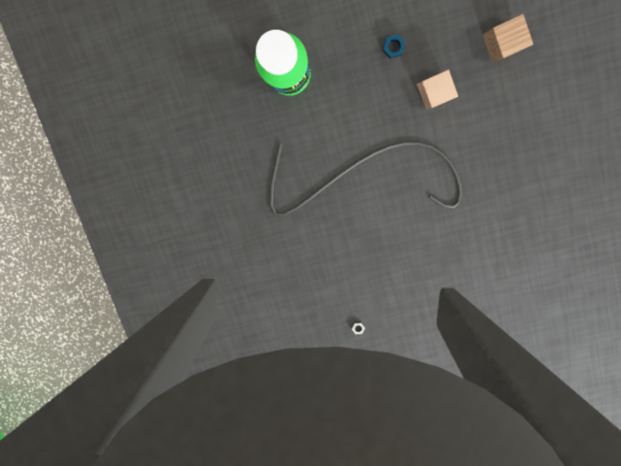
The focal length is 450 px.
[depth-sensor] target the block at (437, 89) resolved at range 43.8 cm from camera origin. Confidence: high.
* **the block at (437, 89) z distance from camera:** 43.8 cm
